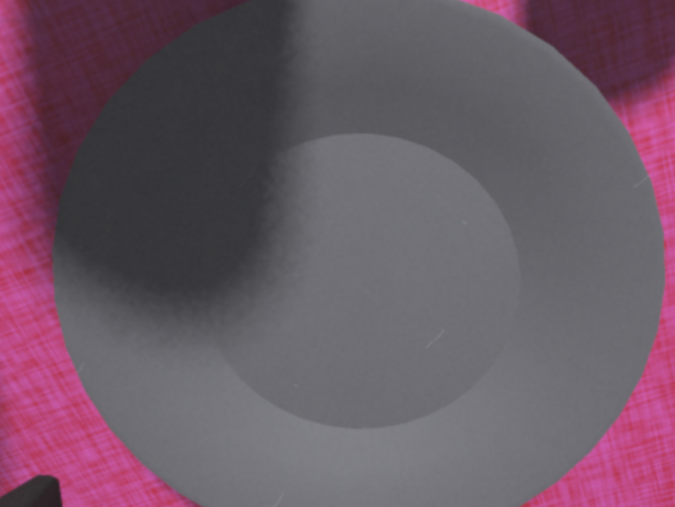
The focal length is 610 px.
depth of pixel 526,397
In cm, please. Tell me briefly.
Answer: About 22 centimetres.
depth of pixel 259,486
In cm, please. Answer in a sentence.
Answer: It's 23 centimetres away.
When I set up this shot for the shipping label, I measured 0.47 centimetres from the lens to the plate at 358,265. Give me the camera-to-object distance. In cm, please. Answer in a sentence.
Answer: That 0.47 centimetres doesn't fit this picture. I'd estimate 21 centimetres.
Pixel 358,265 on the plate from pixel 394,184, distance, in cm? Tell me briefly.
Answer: Just about 3 centimetres.
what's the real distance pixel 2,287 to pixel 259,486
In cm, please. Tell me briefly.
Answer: Around 12 centimetres, point to point.
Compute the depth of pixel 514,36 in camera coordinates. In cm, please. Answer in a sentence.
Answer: Pixel 514,36 sits about 17 centimetres away.
